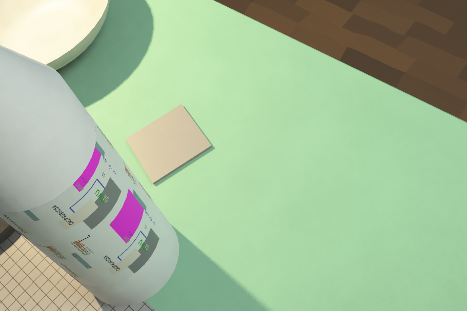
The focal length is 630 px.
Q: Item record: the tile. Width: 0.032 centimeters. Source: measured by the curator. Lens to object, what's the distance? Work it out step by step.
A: 0.032 centimeters can't be right, so I'll go by the picture.
True size ~ 5.7 cm
Opposite edges: (139, 161), (197, 125)
Size in the image = sqrt((197 - 139)**2 + (161 - 125)**2) = 68 px
Depth = focal length * true size / size in the image = 630 * 5.7 / 68 = 52.8 cm
